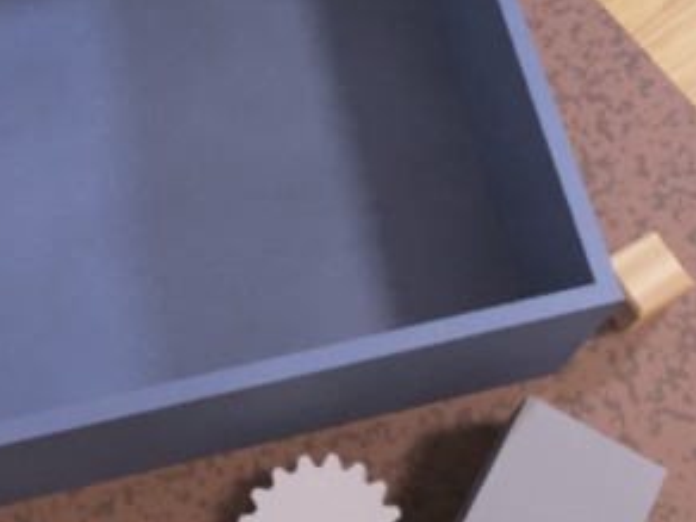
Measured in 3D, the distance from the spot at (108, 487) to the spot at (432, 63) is 161 mm.
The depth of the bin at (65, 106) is 256 mm.
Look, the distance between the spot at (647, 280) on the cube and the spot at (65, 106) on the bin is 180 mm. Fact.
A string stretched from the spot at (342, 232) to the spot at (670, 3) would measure 135 mm.
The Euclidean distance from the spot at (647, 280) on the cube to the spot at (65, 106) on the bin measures 180 mm.
